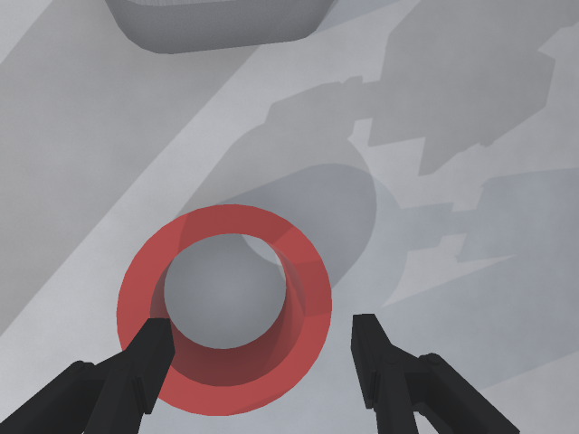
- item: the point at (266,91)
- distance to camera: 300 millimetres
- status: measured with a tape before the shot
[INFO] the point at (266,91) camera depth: 300 millimetres
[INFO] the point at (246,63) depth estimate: 296 millimetres
